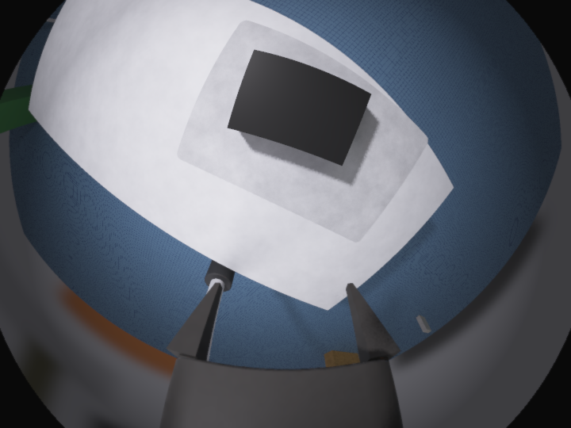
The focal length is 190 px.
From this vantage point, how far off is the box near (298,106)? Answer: 0.29 metres
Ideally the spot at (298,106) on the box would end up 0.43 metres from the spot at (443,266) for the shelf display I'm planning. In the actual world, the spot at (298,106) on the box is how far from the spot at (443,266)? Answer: 2.26 metres
